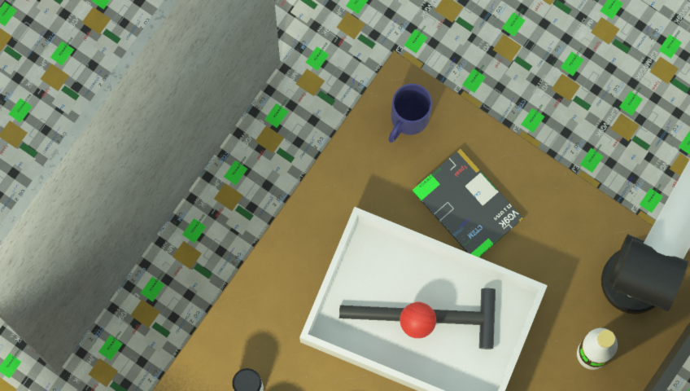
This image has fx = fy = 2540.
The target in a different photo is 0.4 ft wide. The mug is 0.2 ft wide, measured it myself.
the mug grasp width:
0.2 ft.
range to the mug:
13.6 ft.
